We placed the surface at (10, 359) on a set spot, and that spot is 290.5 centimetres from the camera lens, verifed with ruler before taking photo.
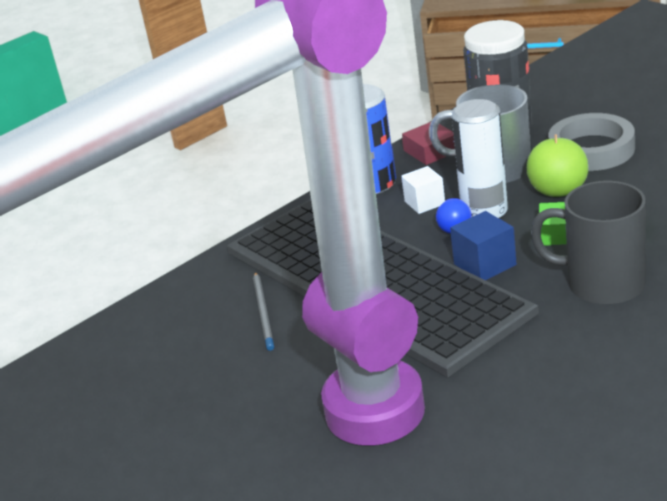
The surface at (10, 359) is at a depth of 290.5 centimetres.
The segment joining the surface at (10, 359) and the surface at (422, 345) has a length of 193.5 centimetres.
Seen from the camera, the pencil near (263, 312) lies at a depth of 127.9 centimetres.
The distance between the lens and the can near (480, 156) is 132.8 centimetres.
